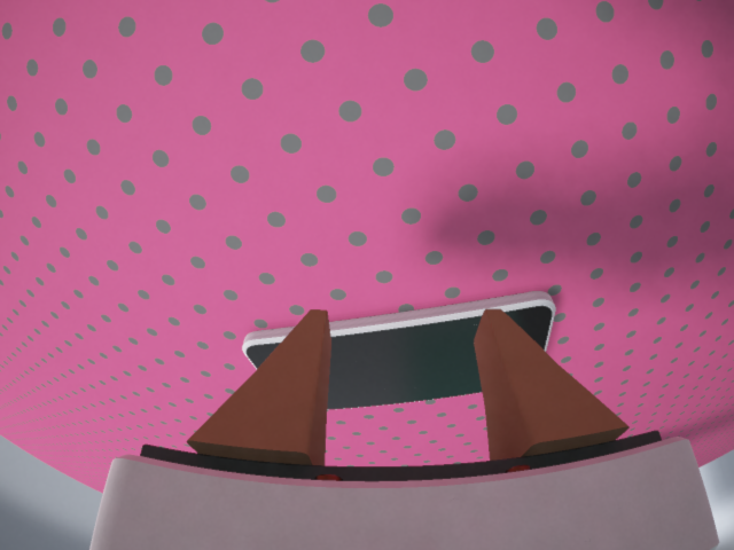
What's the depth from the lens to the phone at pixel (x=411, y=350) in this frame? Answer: 16.2 centimeters
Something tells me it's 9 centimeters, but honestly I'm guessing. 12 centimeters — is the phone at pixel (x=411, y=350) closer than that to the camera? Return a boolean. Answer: False
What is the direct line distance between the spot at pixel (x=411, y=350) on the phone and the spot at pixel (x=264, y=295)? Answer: 6.8 centimeters
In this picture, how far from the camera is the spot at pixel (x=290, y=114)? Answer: 10.1 centimeters
